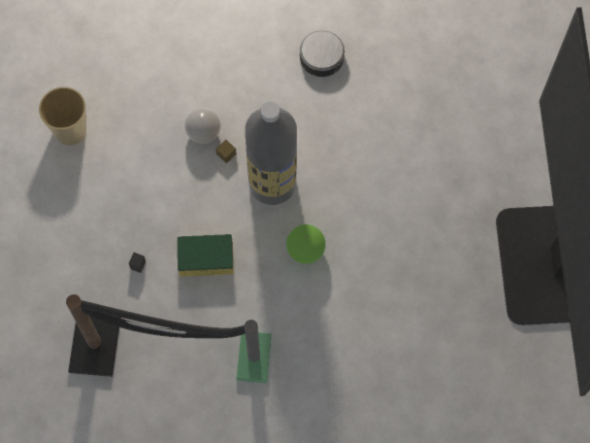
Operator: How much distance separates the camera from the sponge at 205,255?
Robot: The distance from the camera to the sponge at 205,255 is 2.35 m.
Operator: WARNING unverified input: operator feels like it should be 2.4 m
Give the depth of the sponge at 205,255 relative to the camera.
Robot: The range from the camera to the sponge at 205,255 is 2.35 m.
